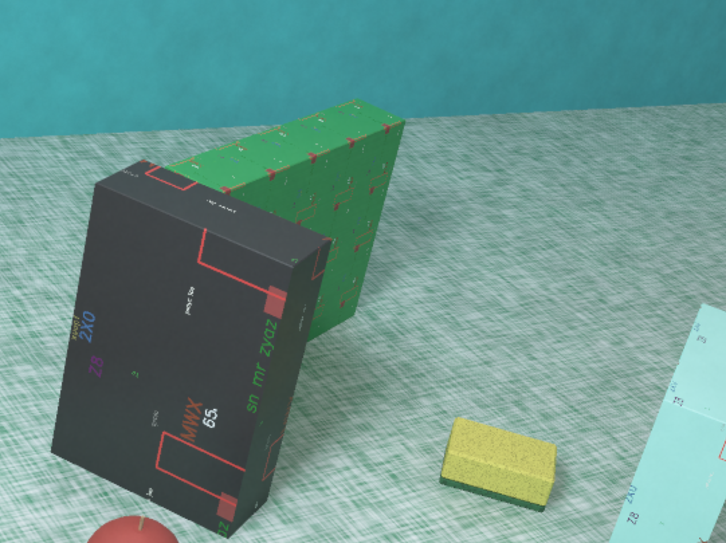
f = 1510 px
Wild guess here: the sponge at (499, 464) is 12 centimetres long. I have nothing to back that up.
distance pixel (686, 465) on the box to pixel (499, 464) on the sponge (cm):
25
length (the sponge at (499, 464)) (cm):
9
